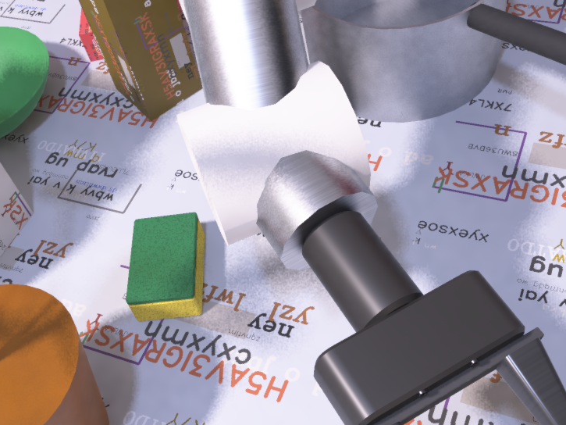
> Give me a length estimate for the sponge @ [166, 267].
Maybe 9.3 cm.
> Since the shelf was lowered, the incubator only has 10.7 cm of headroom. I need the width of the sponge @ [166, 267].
I'd estimate 6.3 cm.
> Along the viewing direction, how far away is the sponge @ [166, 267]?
Estimated at 64 cm.
